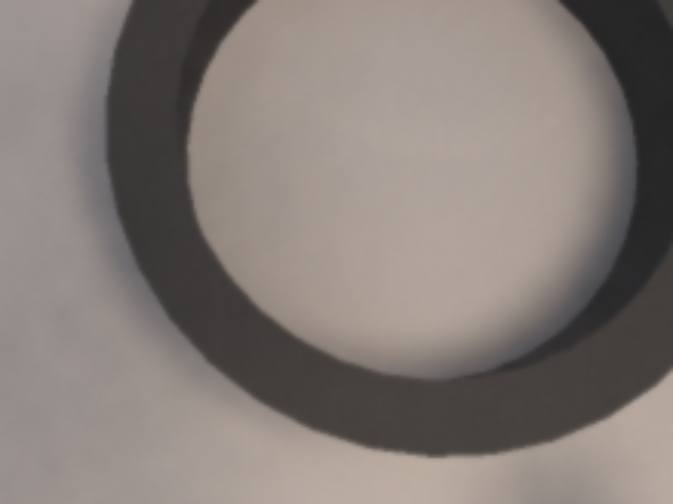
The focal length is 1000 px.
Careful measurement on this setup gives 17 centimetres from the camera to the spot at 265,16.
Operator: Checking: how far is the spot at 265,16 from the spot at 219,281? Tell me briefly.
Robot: Straight line: 5.4 centimetres.
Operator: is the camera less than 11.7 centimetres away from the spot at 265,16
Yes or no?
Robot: No
